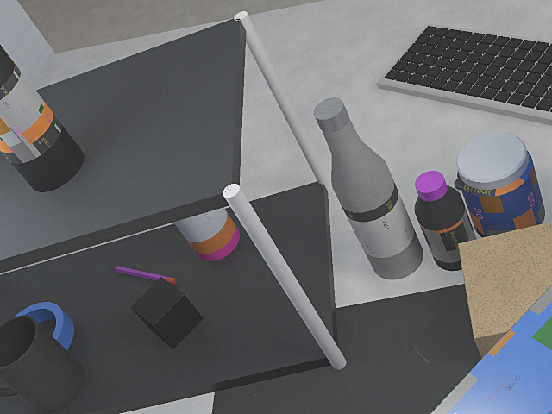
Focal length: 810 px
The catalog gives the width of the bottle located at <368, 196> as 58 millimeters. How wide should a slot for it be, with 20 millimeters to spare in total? 78 millimeters
